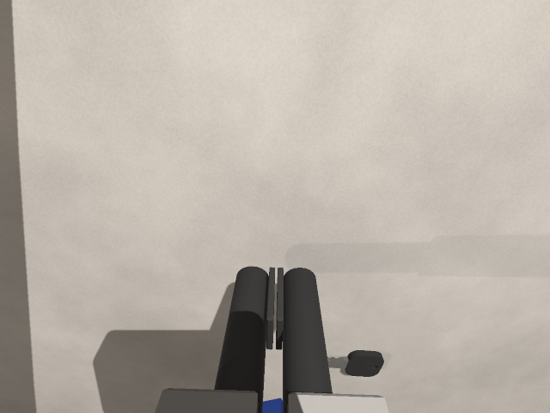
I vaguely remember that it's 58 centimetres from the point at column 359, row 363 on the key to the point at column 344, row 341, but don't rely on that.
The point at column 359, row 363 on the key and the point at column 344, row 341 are 2 centimetres apart.
